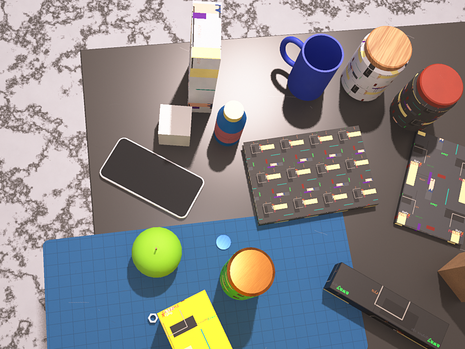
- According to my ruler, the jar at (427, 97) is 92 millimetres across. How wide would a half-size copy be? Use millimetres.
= 46
